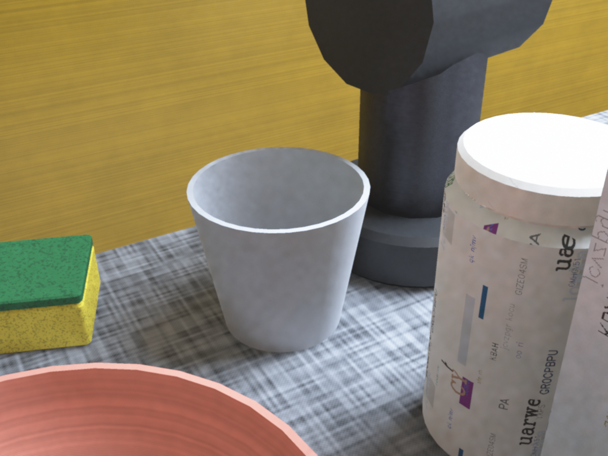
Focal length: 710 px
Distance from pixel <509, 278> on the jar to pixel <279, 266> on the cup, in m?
0.119

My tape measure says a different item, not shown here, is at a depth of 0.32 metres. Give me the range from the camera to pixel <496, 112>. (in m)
0.911

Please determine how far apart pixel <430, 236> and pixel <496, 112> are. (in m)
0.555

